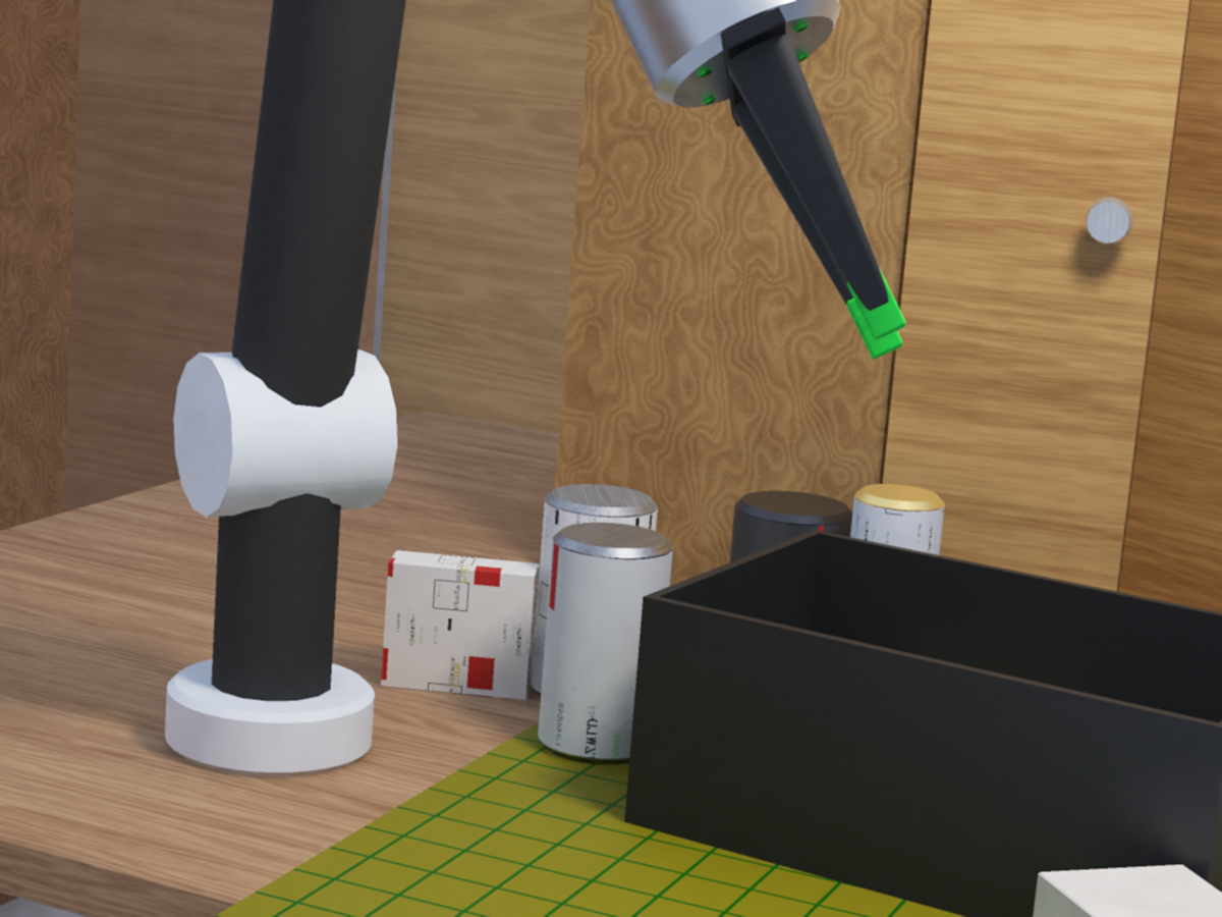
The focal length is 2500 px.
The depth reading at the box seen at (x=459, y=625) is 146 cm.
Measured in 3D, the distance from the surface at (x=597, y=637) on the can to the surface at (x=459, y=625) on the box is 14 cm.
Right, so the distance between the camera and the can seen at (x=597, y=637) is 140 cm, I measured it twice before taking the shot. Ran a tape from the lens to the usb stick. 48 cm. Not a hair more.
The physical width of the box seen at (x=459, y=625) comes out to 9 cm.
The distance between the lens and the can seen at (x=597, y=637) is 140 cm.
